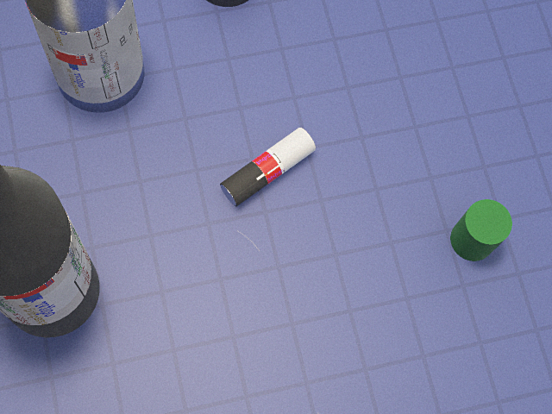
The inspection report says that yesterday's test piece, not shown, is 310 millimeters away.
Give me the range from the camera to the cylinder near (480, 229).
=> ~562 millimeters.
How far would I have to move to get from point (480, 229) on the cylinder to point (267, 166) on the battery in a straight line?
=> ~138 millimeters.
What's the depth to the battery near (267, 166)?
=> ~591 millimeters.
